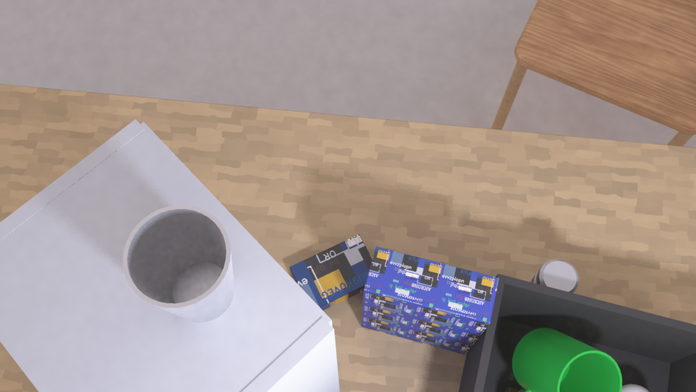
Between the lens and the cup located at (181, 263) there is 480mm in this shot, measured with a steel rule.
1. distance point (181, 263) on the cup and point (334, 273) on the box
It comes to 474mm.
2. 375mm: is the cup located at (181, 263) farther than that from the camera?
Yes
